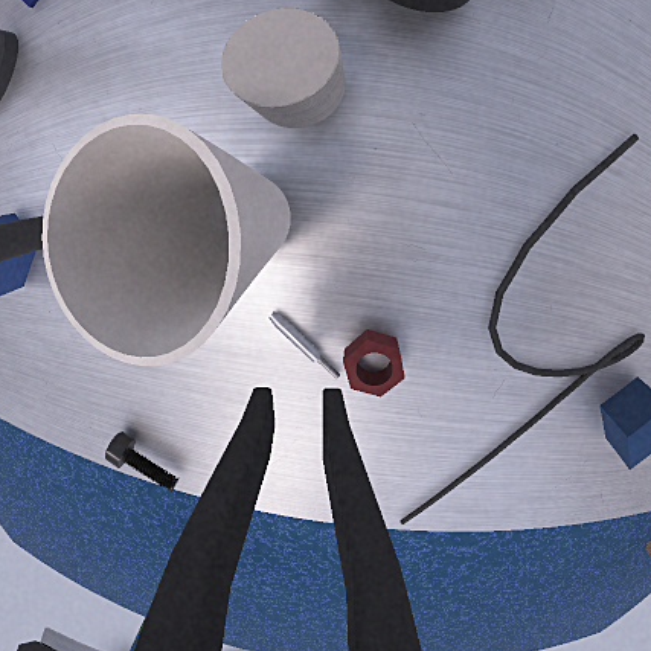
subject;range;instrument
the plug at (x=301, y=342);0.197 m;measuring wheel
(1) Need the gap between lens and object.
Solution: 0.197 m.
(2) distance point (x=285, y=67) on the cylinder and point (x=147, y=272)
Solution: Around 0.104 m.
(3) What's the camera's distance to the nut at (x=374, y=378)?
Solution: Around 0.199 m.
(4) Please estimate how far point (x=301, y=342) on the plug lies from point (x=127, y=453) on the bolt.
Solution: Around 0.186 m.
